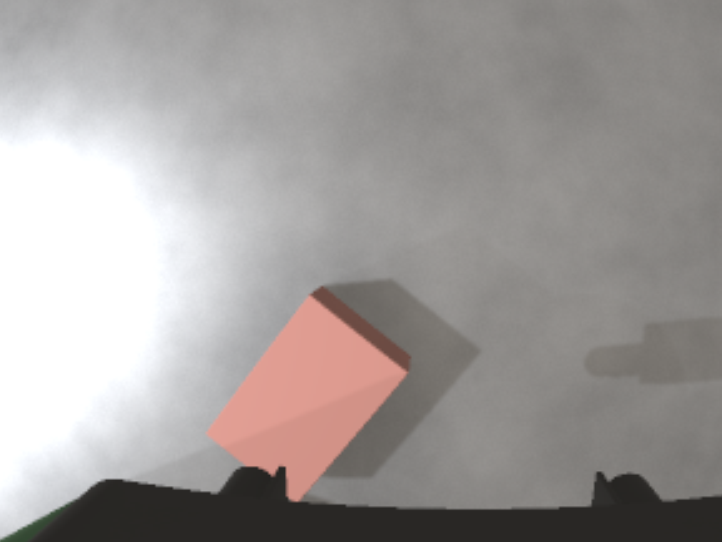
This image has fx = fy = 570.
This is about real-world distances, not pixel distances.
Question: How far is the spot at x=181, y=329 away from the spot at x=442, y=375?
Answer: Roughly 0.11 m in a straight line.

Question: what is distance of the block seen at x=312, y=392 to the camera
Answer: Estimated at 0.203 m.

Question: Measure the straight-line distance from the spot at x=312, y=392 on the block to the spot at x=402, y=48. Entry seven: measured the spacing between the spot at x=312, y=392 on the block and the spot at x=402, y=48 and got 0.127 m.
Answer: Straight line: 0.127 m.

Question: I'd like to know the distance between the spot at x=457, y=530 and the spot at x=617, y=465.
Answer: 0.18 m

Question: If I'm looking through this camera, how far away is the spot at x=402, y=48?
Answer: It's 0.199 m away.

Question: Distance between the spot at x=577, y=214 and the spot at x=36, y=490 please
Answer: It comes to 0.276 m.

